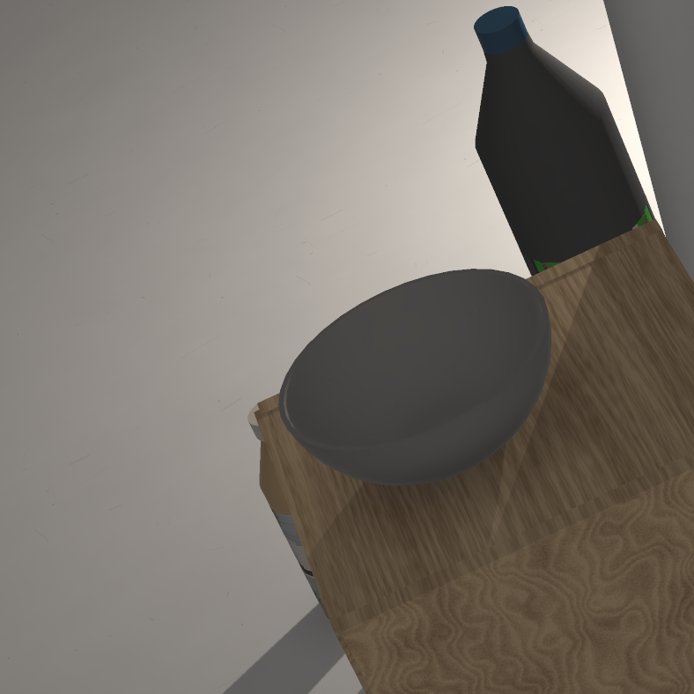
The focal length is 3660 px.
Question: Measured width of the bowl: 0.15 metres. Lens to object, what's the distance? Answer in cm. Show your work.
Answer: Actual size = 15.0 cm (your figure)
Opposite edges: (299, 443), (549, 318)
Size in the image = sqrt((549 - 299)^2 + (443 - 318)^2) = 280 px
Distance from the camera = focal length * actual size / size in the image = 3660 * 15.0 / 280 = 196.1 cm
